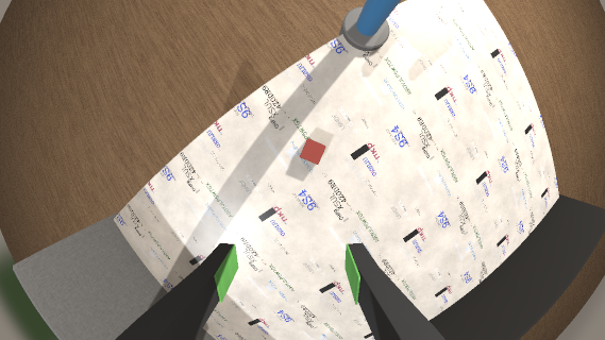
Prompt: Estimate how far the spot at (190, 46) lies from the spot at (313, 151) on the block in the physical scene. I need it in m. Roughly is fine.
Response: 1.03

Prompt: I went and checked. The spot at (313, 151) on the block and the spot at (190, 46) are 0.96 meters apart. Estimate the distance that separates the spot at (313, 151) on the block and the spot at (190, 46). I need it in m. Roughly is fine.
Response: 0.96

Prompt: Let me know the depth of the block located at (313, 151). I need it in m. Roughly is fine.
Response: 0.37

